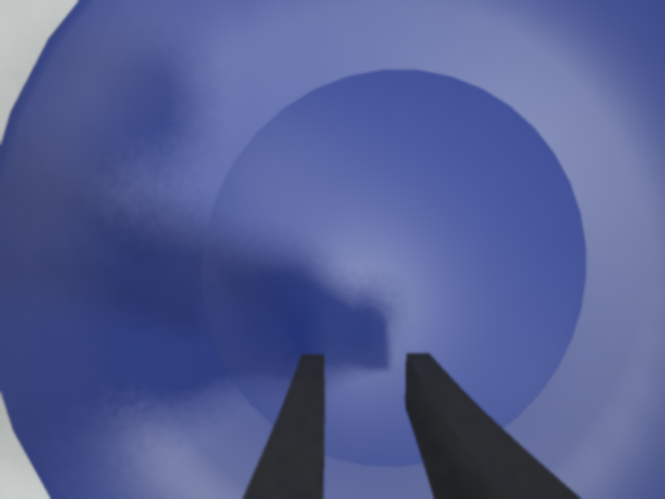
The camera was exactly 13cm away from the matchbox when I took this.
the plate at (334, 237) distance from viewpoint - 13.1cm
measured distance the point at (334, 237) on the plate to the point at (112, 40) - 8.1cm
